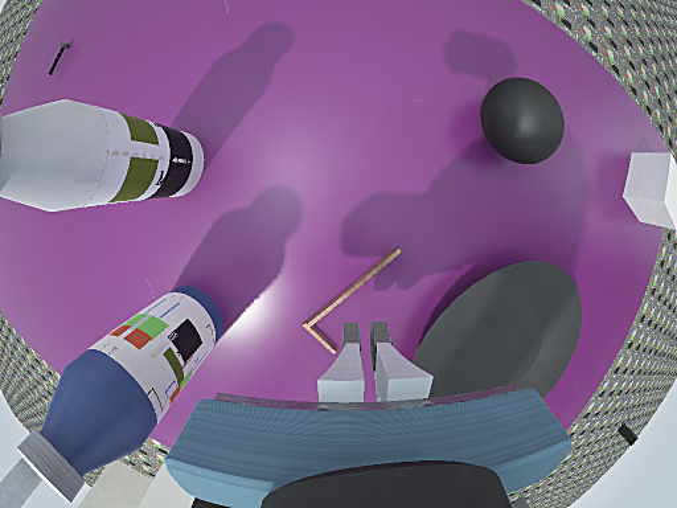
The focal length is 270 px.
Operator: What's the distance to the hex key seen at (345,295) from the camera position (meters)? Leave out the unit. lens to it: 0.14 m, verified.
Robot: 0.14
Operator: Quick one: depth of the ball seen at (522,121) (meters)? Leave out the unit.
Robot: 0.085
